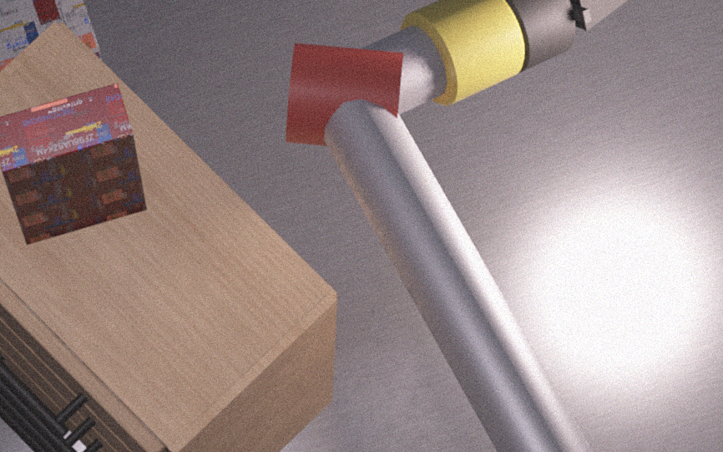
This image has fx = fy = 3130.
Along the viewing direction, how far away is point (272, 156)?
approx. 2.62 meters
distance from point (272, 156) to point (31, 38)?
approx. 0.22 meters
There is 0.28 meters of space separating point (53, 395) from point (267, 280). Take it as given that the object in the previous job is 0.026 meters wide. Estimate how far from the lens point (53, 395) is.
approx. 2.39 meters
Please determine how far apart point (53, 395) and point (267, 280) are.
0.28 meters
